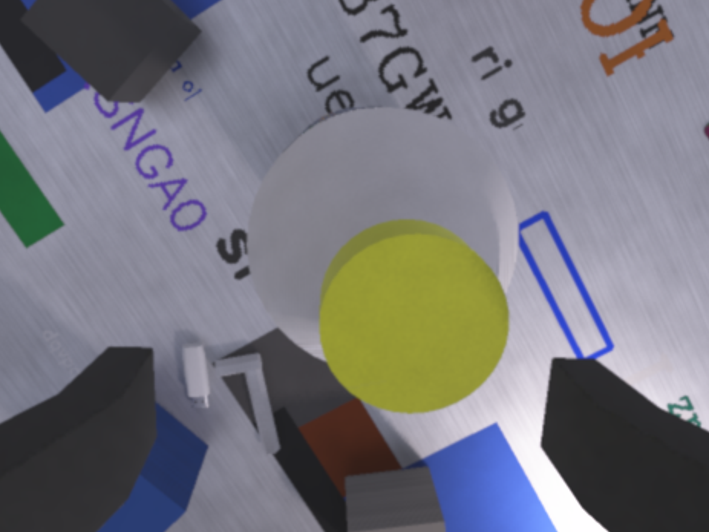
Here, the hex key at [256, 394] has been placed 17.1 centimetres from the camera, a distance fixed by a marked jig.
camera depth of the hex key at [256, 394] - 17.1 centimetres
